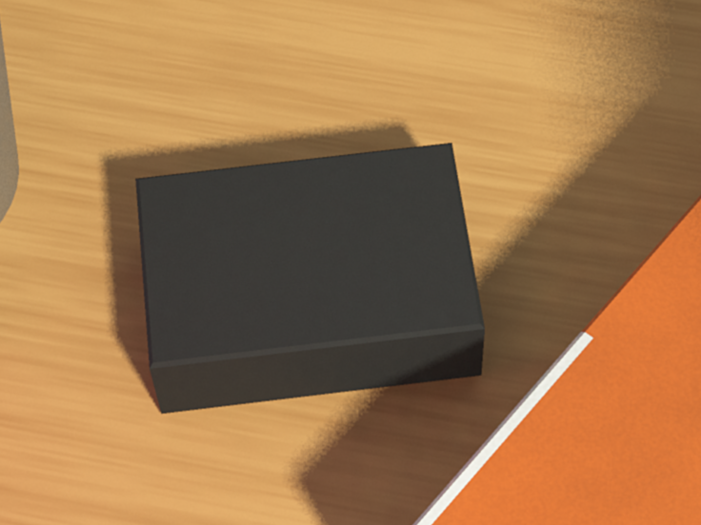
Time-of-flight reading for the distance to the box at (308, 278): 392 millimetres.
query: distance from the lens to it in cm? 39.2 cm.
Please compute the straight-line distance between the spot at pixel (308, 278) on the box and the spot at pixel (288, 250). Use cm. 0.8 cm.
